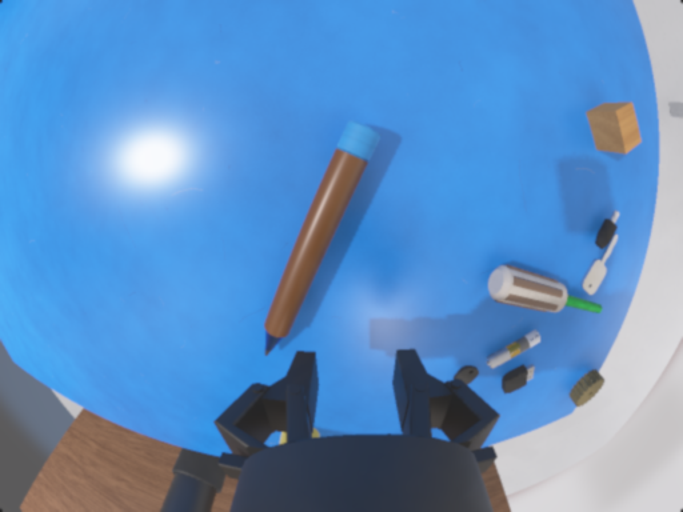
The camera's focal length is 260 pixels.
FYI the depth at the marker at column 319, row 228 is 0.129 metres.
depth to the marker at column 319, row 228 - 0.129 metres
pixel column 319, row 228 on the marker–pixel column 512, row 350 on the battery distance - 0.176 metres
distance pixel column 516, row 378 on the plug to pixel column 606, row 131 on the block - 0.212 metres
